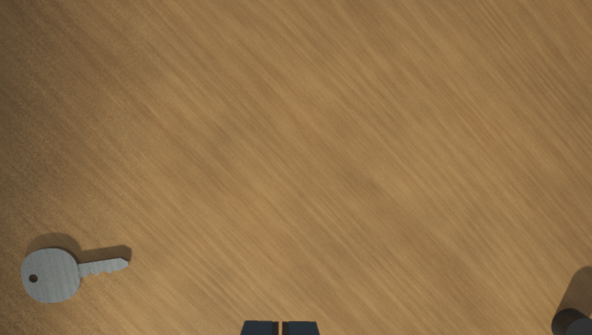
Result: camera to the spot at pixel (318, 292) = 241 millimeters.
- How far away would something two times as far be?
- 482 millimeters
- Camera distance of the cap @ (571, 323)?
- 239 millimeters
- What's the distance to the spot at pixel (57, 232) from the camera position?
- 228 millimeters
